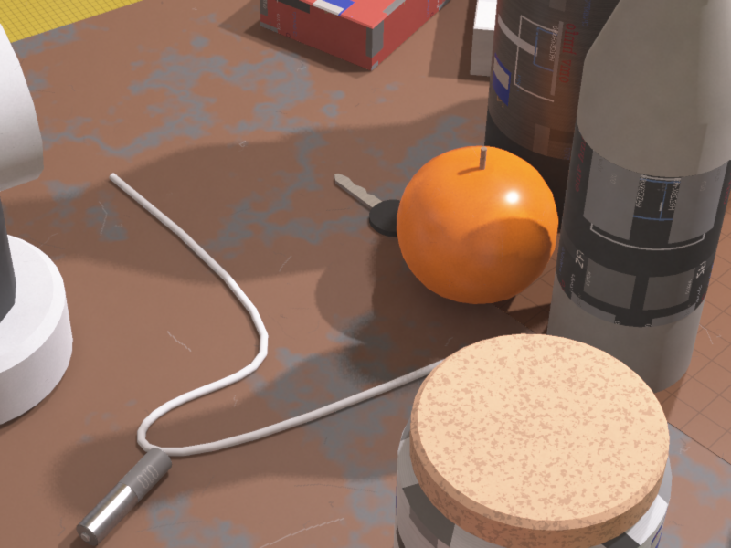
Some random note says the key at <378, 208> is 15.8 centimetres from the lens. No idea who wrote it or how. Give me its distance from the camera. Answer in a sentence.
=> The range from the camera to the key at <378, 208> is 71 centimetres.
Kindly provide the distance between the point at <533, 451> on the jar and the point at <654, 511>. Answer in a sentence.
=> The 3D distance between the point at <533, 451> on the jar and the point at <654, 511> comes to 4.3 centimetres.
